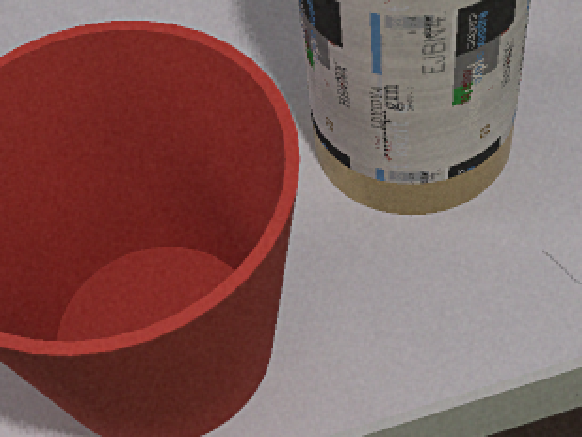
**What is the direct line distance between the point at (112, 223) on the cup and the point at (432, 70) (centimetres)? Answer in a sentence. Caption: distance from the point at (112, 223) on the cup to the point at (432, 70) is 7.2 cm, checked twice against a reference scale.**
I get 7.2 cm.

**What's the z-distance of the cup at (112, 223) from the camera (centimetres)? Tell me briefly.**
22.1 cm.

